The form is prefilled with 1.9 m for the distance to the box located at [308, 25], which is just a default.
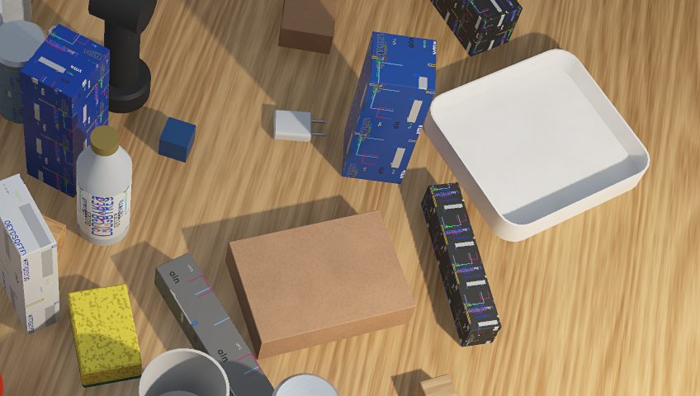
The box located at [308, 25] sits 1.72 m from the camera.
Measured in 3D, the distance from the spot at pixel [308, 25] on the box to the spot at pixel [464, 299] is 0.41 m.
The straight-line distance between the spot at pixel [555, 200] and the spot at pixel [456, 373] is 0.27 m.
